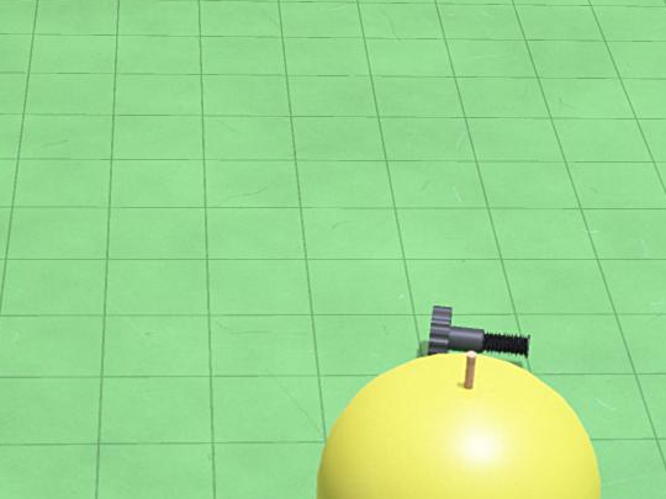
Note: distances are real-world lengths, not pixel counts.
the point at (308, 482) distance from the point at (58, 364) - 0.09 meters.
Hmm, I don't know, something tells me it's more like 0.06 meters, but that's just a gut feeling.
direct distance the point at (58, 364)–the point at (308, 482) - 0.09 meters.
